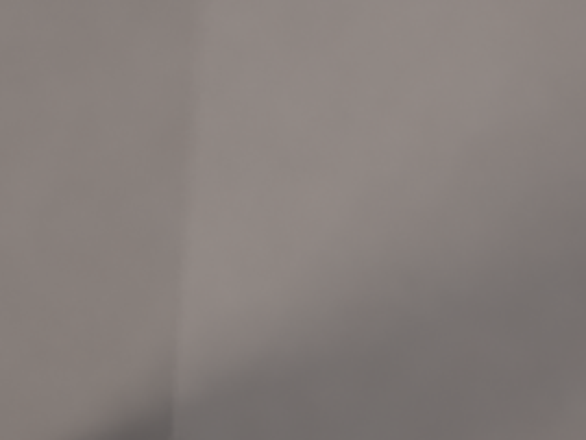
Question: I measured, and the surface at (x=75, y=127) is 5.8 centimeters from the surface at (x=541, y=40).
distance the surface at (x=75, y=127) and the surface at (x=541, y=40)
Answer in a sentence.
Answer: The vector from the surface at (x=75, y=127) to the surface at (x=541, y=40) has a length of 5.8 centimeters.

